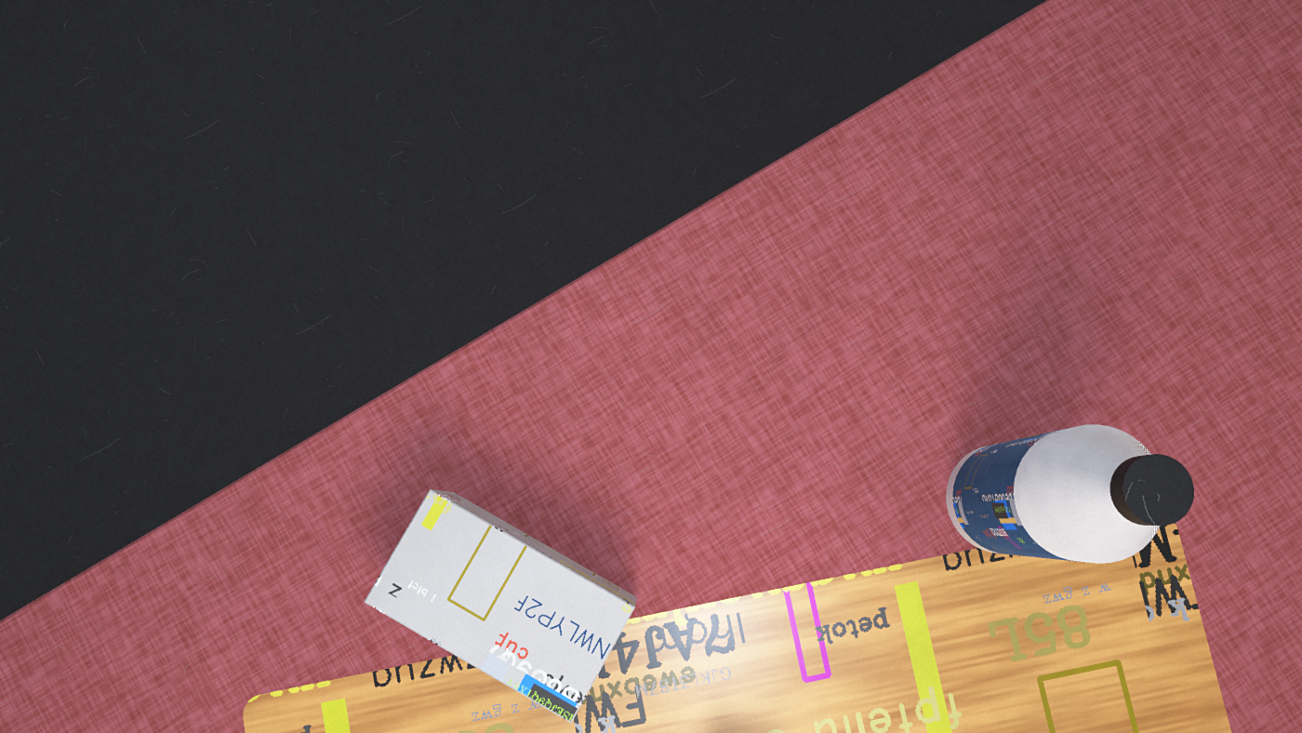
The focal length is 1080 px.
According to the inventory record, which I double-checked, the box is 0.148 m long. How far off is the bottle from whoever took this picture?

It's 0.573 m away.

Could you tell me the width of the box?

0.085 m wide.

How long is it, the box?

You said it's 0.148 m.

